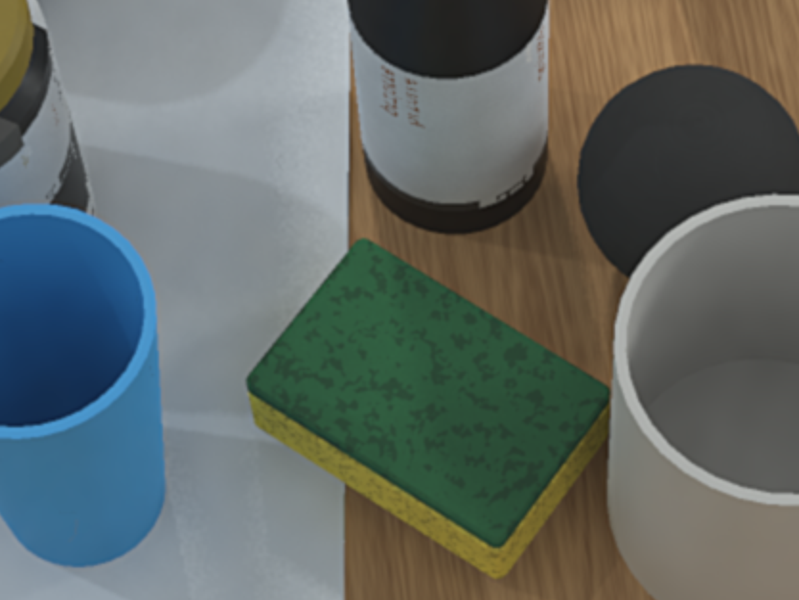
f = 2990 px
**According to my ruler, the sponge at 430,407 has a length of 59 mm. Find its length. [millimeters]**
59

